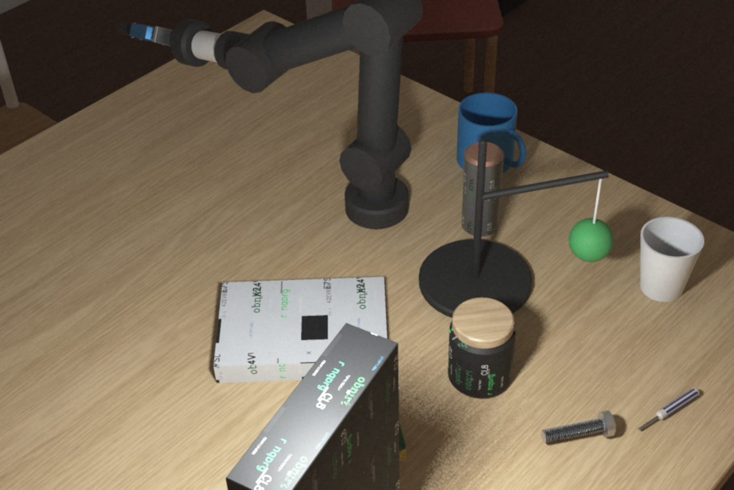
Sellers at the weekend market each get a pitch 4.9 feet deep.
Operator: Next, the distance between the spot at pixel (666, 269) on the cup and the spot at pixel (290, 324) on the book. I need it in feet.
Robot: 1.6
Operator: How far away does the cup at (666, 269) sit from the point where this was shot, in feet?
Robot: 4.6
